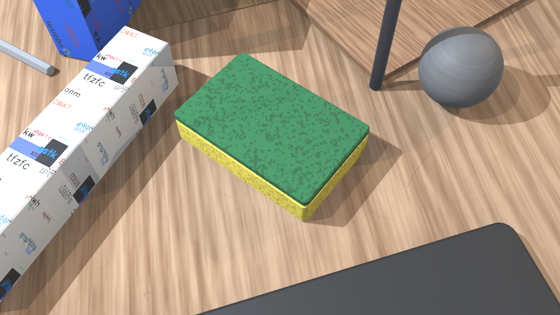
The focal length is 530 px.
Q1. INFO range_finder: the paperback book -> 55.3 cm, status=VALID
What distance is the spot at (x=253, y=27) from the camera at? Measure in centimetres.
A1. 43.4 cm

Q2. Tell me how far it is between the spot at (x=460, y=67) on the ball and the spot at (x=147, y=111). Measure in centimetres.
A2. 21.5 cm

